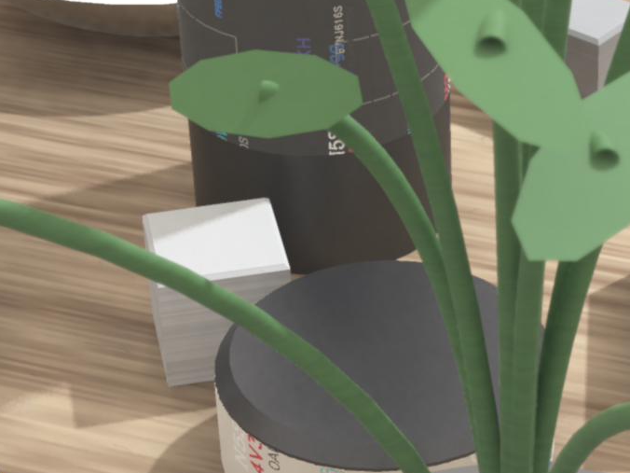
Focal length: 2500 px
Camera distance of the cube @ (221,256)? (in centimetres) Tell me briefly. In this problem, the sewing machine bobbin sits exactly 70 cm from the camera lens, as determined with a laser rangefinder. 66 centimetres.
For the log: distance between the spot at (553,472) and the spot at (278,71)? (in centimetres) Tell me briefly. Looks like 7.7 centimetres.
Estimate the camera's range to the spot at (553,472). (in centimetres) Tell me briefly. Roughly 39.6 centimetres from the viewpoint.
